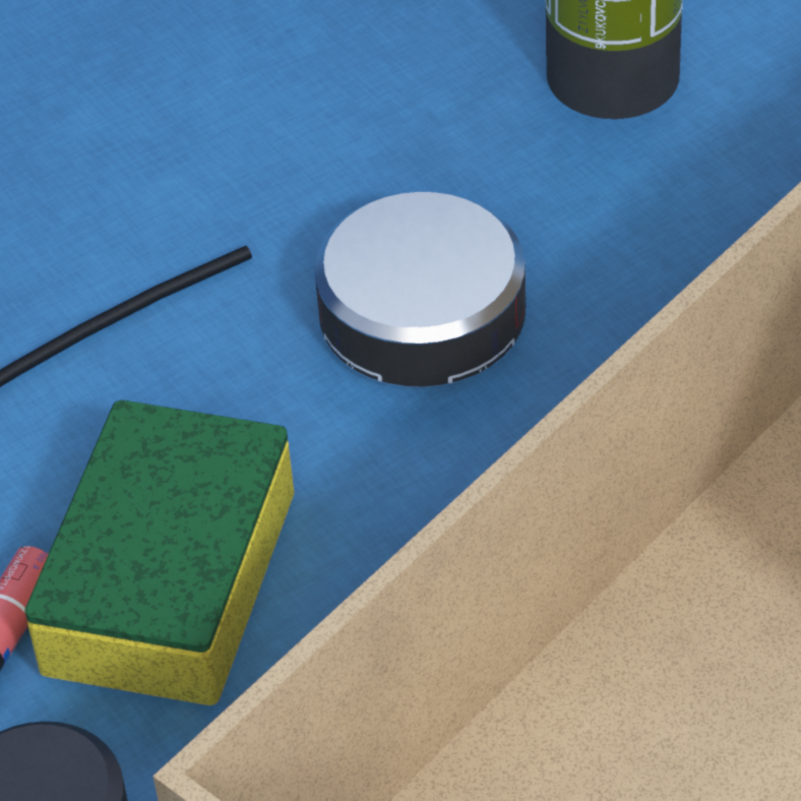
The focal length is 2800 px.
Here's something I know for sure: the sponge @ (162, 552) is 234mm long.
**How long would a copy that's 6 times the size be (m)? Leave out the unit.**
1.404

